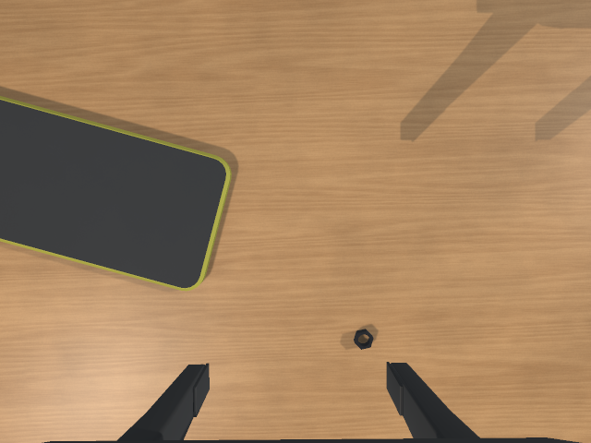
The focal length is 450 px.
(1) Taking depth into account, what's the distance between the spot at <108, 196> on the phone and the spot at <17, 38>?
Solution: 10 centimetres
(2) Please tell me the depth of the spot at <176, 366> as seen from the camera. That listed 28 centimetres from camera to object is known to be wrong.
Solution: 26 centimetres
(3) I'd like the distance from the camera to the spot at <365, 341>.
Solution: 26 centimetres
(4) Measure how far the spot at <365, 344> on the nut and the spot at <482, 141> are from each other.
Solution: 13 centimetres
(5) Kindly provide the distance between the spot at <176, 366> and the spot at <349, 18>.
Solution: 22 centimetres
